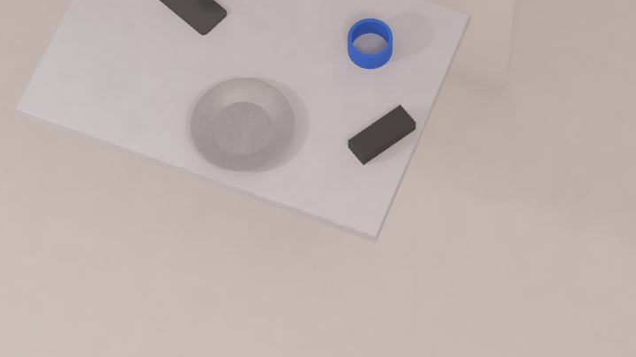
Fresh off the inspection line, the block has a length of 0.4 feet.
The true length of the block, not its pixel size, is 0.4 feet.
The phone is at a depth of 14.2 feet.
